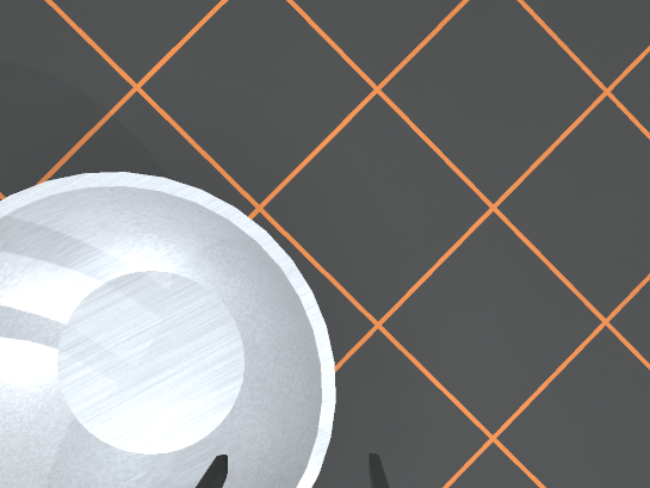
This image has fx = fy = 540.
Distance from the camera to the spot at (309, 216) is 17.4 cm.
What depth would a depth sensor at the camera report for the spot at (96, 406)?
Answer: approx. 16.8 cm
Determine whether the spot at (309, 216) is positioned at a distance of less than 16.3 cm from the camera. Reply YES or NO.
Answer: NO
